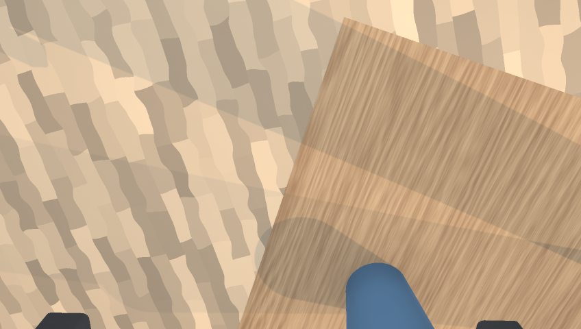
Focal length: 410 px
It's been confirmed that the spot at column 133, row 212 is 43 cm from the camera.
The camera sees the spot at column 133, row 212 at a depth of 43 cm.
